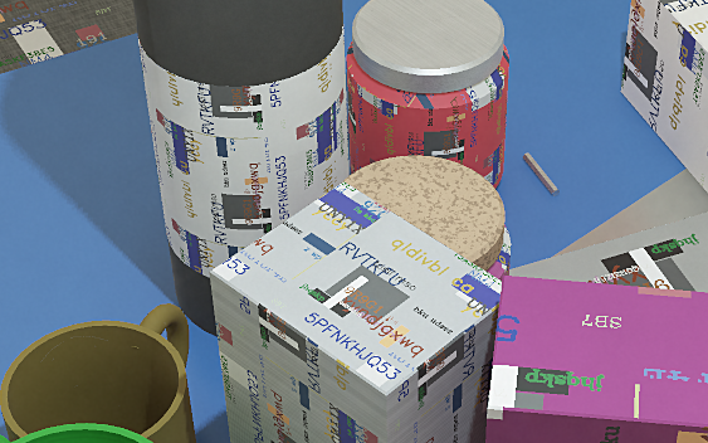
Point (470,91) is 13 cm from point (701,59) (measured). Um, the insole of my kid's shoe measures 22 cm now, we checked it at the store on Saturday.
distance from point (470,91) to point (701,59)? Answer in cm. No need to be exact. 13 cm.
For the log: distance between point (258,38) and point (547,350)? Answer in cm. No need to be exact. 21 cm.
